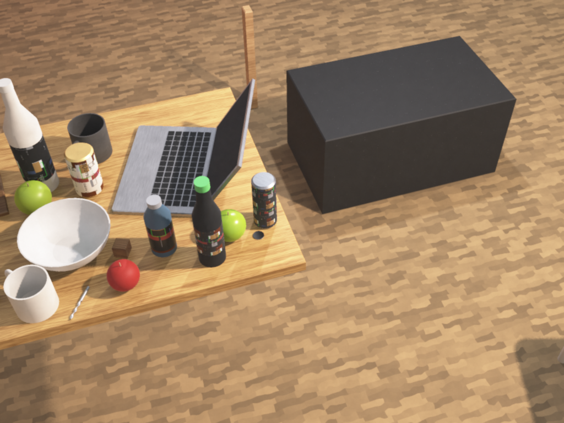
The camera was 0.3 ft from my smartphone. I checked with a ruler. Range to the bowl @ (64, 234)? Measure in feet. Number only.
5
